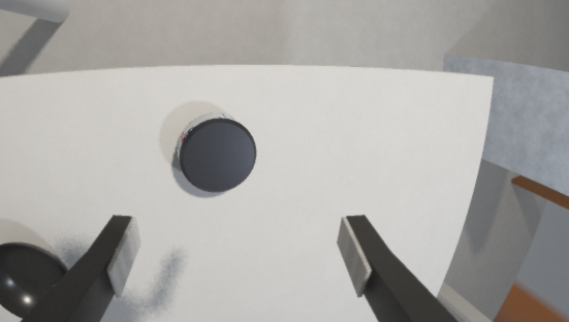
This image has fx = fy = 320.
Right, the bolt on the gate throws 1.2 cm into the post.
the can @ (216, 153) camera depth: 33.1 cm.
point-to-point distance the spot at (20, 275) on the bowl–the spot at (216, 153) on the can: 33 cm.
